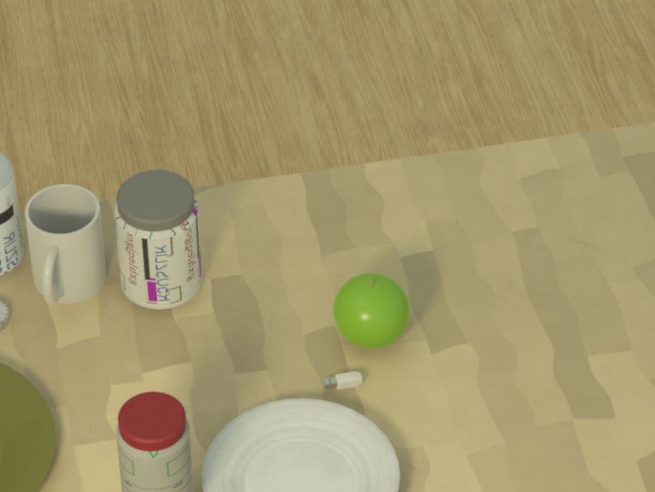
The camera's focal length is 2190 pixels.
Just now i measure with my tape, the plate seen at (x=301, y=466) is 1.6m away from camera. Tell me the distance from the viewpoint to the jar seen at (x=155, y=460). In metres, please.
1.48
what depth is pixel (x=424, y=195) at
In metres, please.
1.81
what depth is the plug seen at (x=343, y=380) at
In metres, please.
1.65
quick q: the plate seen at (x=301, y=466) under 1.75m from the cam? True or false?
True
